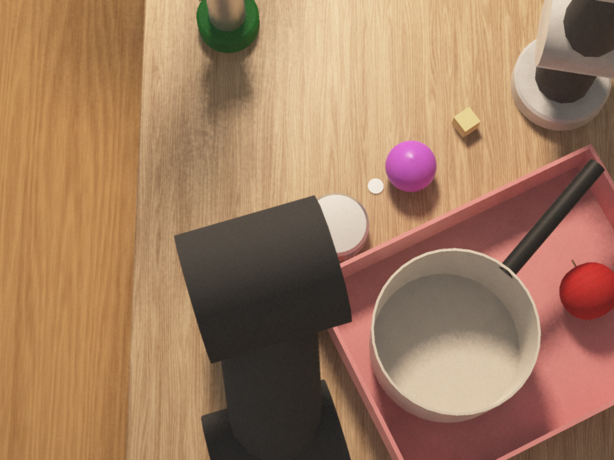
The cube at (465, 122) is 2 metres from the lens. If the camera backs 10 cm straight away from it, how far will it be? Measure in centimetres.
210 cm.
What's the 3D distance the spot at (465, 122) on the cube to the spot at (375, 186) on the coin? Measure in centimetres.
Around 18.7 cm.
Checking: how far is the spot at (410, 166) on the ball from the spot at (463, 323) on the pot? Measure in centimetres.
Around 27.1 cm.
